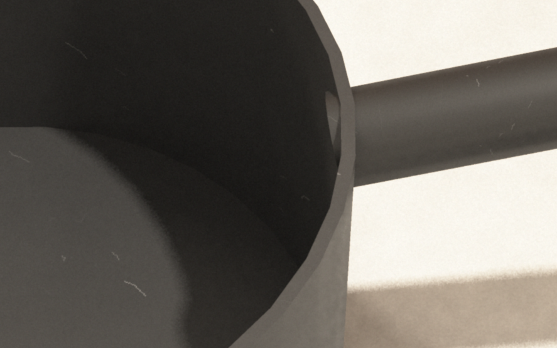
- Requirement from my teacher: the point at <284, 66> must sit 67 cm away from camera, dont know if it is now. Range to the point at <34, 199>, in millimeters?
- ~643 mm
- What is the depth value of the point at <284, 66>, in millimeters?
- ~584 mm
